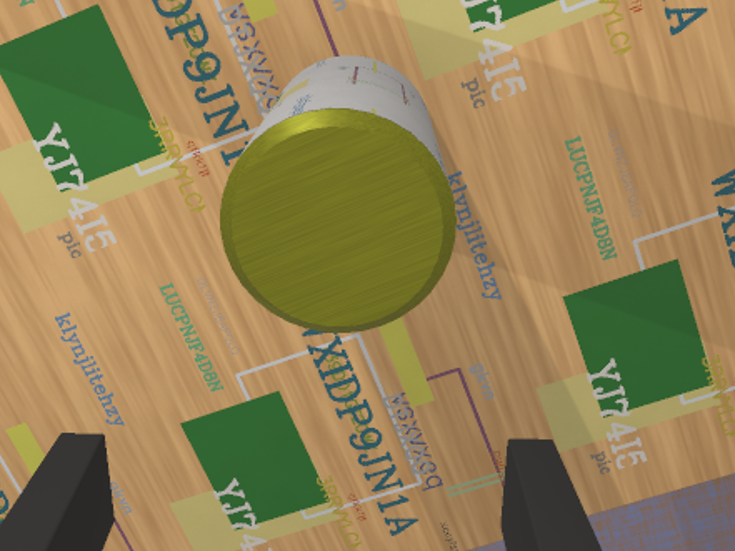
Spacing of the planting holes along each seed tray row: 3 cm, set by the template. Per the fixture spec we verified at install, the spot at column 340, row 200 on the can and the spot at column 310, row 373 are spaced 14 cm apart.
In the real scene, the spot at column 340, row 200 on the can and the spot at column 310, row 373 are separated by 14 cm, point to point.
